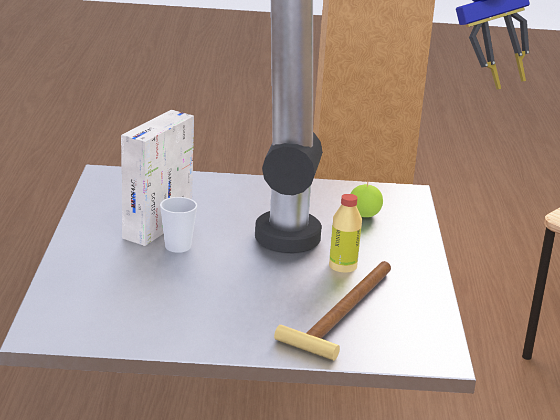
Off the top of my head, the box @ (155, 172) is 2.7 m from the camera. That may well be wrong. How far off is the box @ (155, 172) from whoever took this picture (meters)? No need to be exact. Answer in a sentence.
The camera is 2 m from the box @ (155, 172).
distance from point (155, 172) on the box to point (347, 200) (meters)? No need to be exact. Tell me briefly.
Just about 0.4 m.
